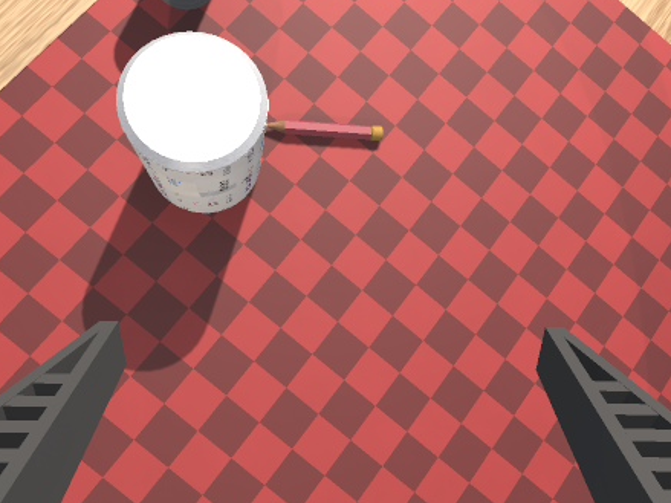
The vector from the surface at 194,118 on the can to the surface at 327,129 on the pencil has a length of 13 centimeters.
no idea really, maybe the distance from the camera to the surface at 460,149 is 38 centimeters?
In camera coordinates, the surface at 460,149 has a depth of 42 centimeters.
